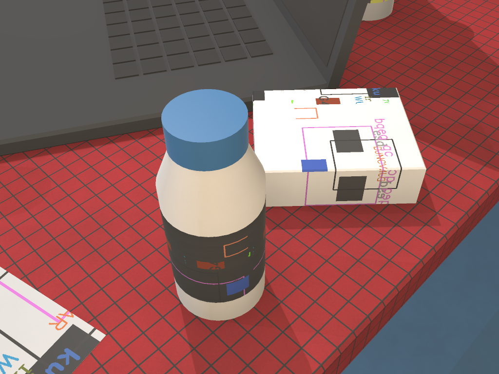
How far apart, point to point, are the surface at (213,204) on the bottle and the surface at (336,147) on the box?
11.4 cm

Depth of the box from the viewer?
28.1 cm

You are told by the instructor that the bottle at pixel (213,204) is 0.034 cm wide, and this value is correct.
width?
It looks closer to 4.1 cm, so I'd double-check that 0.034 cm.

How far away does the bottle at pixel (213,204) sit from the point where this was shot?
18.8 cm

